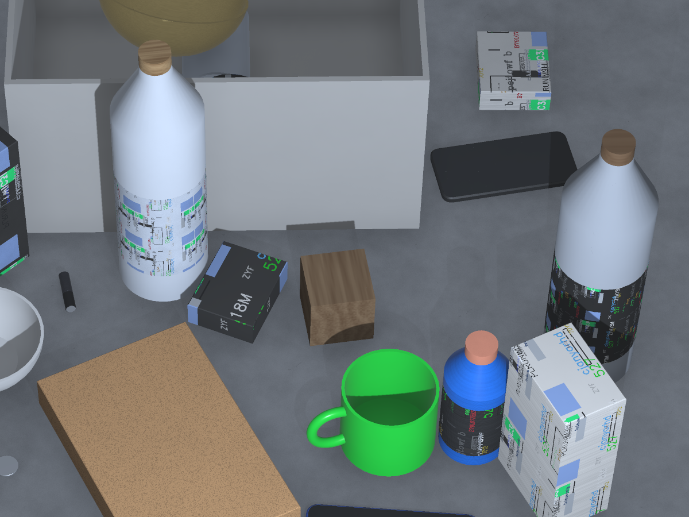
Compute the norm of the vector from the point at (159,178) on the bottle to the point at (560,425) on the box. 0.45 metres
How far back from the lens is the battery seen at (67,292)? 2.7 metres
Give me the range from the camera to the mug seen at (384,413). 2.63 metres
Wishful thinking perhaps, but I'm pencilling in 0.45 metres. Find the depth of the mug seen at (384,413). 2.63 metres
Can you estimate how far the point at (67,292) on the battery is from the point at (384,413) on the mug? 0.34 metres
